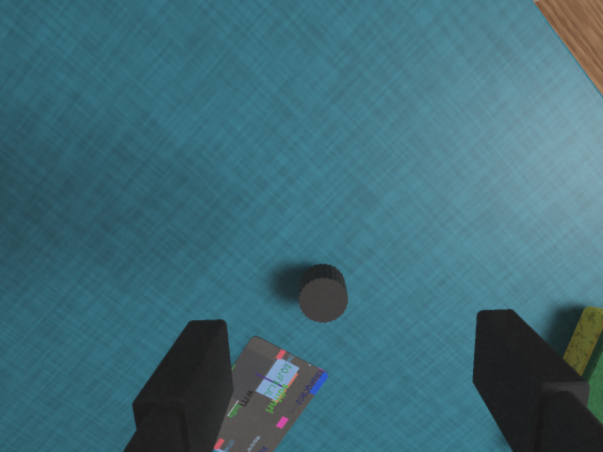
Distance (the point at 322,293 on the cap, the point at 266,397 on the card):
9 cm
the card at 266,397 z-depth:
25.2 cm
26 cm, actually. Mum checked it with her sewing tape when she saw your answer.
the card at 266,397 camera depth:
26 cm
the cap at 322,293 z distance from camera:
21.7 cm
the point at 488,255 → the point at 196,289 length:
17.5 cm
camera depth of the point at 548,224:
22.4 cm
